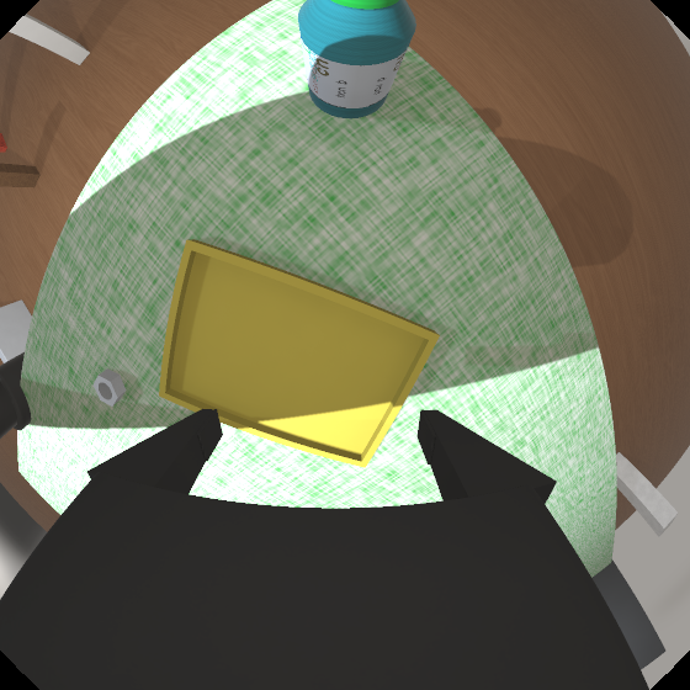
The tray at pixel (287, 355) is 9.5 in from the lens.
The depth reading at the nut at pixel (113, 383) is 9.2 in.
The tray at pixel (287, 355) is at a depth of 9.5 in.
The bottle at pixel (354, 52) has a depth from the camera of 3.6 in.
